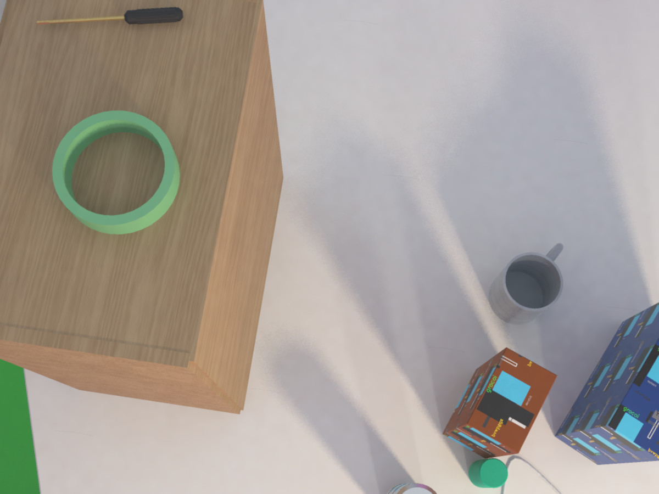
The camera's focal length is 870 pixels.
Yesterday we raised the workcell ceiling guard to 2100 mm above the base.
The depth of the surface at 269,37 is 1185 mm.
